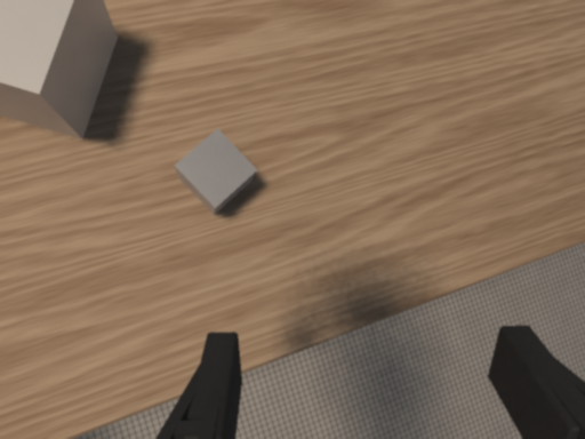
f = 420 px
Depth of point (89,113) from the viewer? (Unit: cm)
22.7
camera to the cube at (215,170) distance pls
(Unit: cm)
21.1
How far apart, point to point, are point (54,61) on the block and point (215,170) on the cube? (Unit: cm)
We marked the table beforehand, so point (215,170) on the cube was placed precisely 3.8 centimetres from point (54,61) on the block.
3.8
